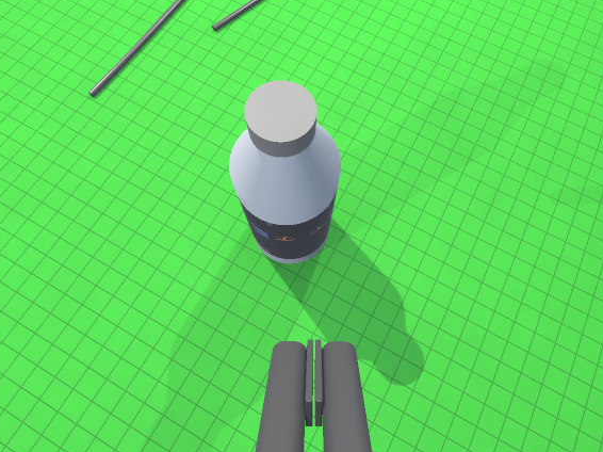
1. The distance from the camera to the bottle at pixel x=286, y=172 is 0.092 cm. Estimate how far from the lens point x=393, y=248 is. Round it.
I'd say 31 cm.
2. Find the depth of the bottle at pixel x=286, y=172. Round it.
0.092 cm can't be right. It looks like about 18 cm.
